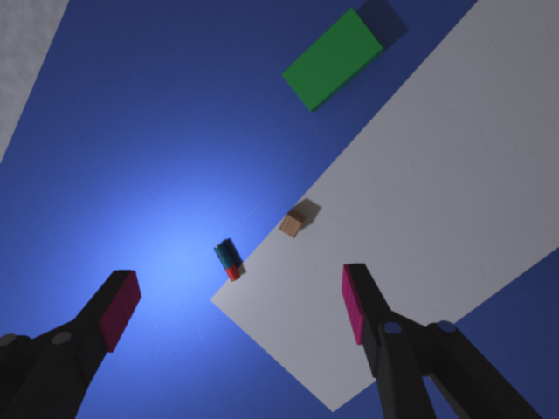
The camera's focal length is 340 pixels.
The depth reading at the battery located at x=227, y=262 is 18 in.
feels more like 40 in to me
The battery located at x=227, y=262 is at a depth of 18 in.
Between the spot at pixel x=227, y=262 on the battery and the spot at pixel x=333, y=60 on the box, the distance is 11 in.
